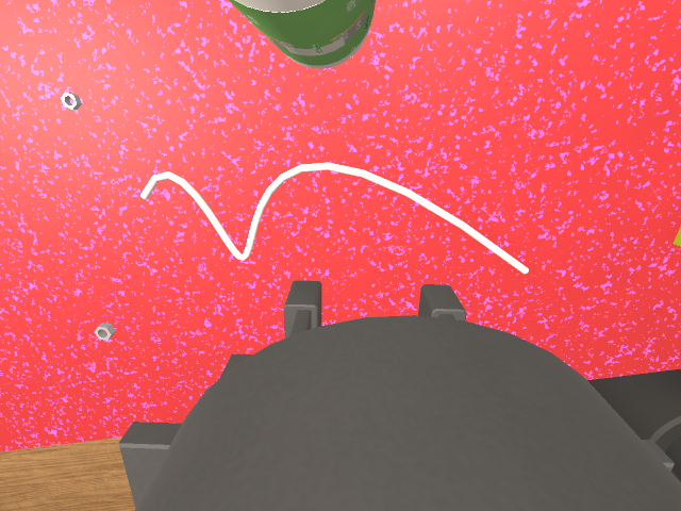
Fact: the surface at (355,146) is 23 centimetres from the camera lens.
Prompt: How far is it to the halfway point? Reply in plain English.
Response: Going by the figure you gave, it's 11.5 centimetres.

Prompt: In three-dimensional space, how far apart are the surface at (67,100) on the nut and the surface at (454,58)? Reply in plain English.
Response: I get 24.1 centimetres.

